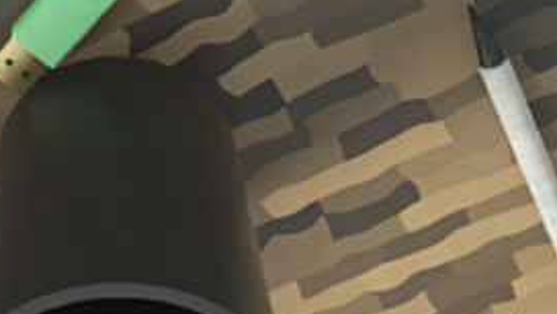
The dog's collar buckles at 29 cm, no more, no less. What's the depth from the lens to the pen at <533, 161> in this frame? Approximately 27 cm.
